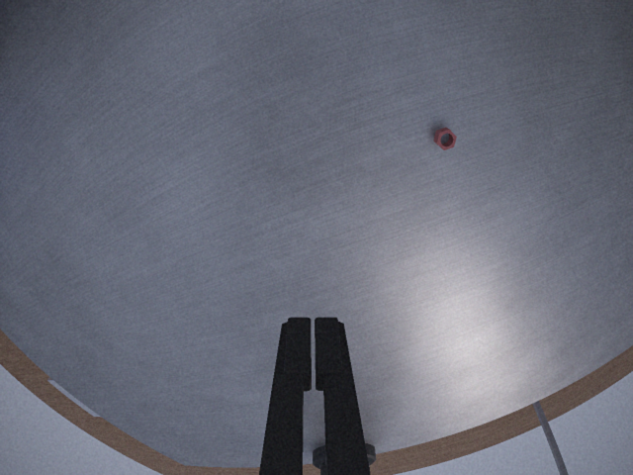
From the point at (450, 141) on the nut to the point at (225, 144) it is 11.1 centimetres.
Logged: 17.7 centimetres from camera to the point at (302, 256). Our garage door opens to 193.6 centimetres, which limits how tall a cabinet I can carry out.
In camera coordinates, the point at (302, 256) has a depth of 17.7 centimetres.
